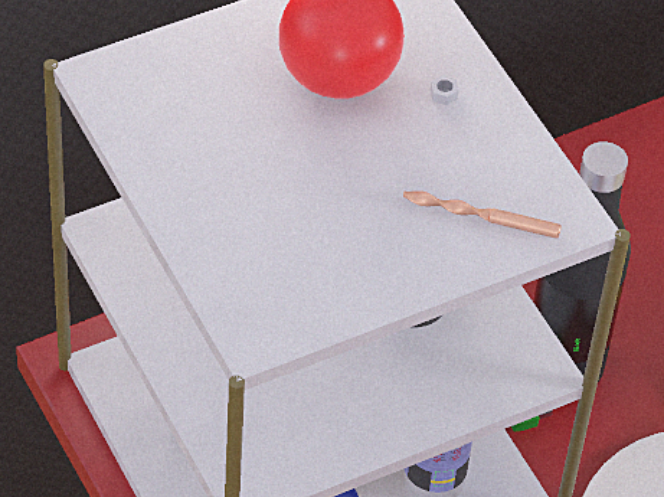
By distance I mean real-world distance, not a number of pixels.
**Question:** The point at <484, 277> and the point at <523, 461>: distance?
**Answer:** Approx. 0.33 m.

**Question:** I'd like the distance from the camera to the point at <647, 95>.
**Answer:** Approx. 2.62 m.

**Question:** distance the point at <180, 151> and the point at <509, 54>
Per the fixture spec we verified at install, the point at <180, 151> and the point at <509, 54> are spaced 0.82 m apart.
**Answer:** 0.82 m.

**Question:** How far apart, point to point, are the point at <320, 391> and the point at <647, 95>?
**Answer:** Approx. 0.94 m.

